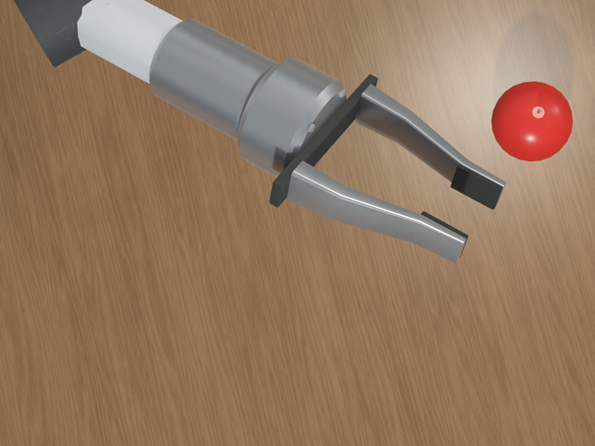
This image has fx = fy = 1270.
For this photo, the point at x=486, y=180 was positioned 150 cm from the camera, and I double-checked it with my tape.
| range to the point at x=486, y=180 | 150 cm |
